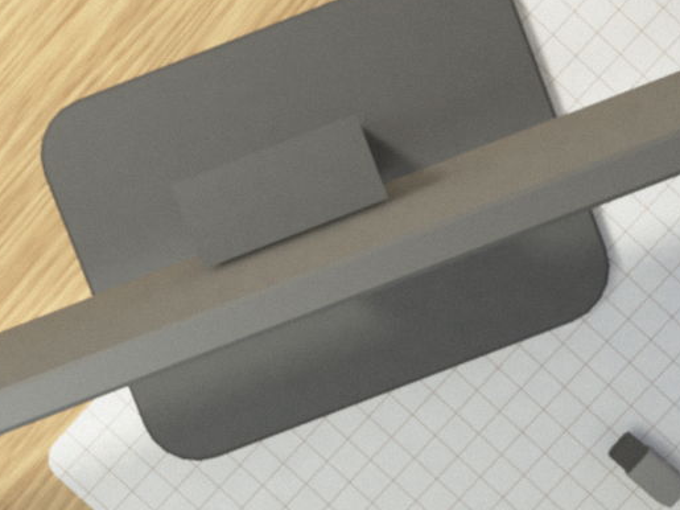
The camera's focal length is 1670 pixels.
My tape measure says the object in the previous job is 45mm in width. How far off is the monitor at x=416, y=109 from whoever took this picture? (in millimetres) Around 731 millimeters.
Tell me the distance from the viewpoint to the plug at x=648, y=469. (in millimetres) Close to 736 millimeters.
